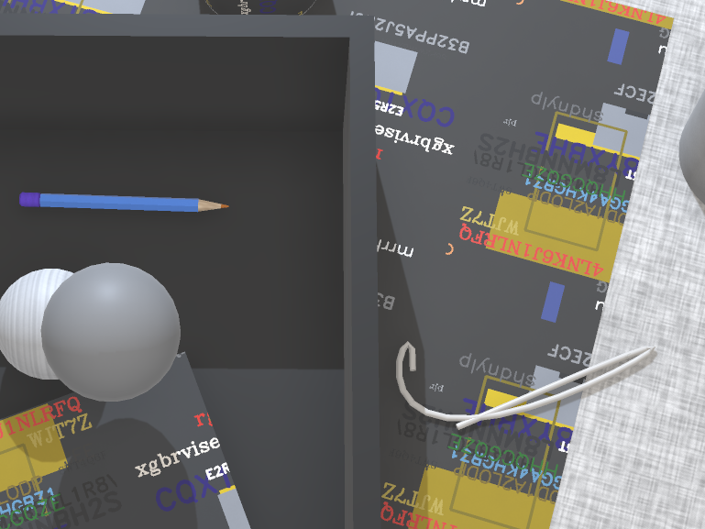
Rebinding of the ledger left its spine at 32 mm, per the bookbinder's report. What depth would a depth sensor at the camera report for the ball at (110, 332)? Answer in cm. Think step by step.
Real span ~ 6.5 cm
Edges: (41, 332), (180, 332)
Apparent span = 180 - 41 = 139 px
Focal length ~ 1700 px
Depth = focal length * real span / apparent span = 1700 * 6.5 / 139 = 79.5 cm
